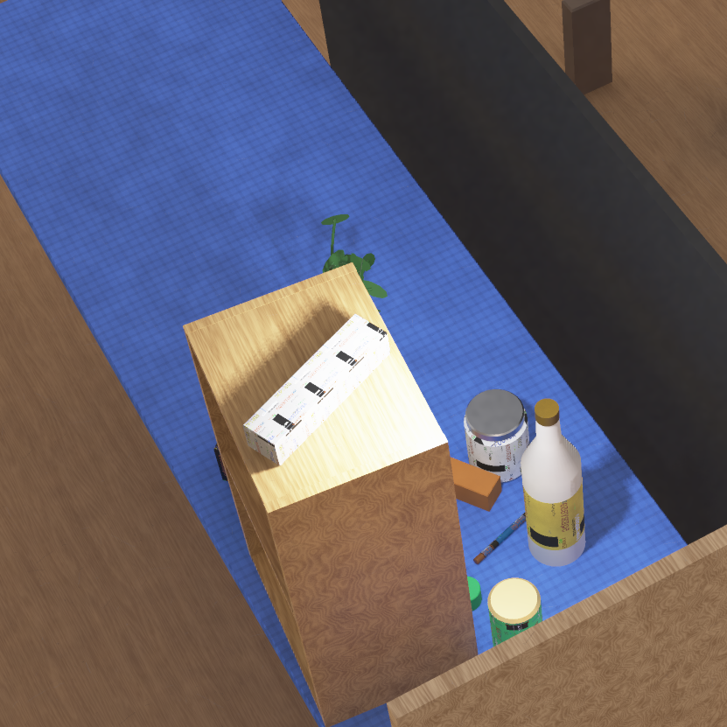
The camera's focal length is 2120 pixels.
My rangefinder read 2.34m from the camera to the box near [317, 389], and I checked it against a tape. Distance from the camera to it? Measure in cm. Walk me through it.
Depth ≈ 234.0 cm (given)
So the depth is 234.0 cm.
